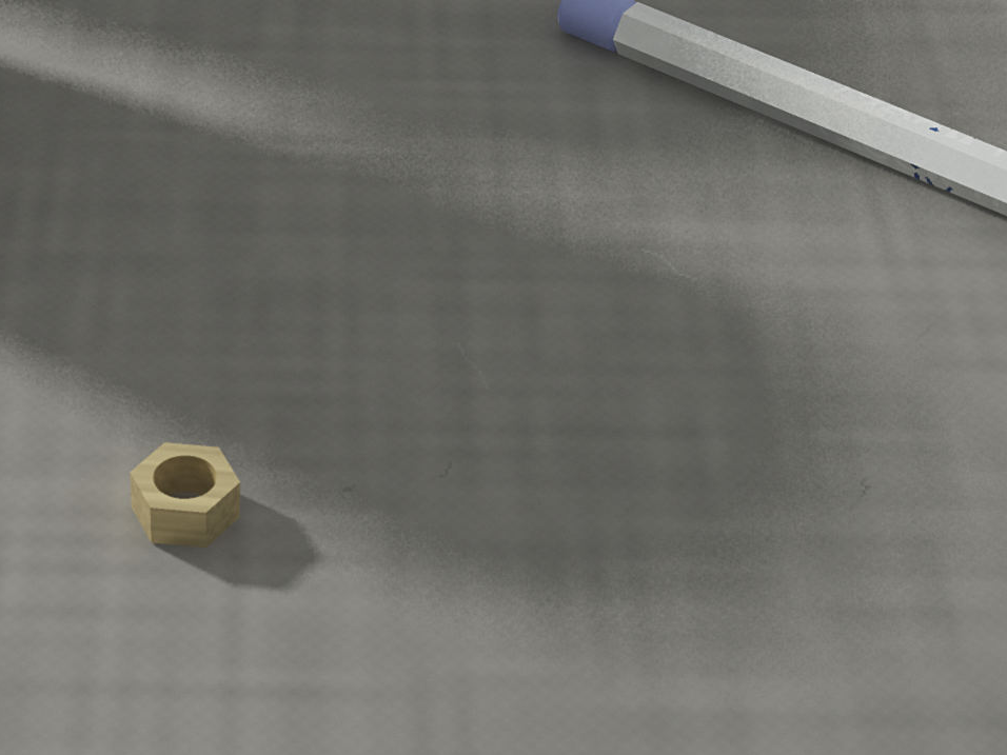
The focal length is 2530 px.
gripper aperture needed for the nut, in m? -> 0.014 m
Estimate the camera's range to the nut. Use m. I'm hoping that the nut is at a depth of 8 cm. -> 0.343 m
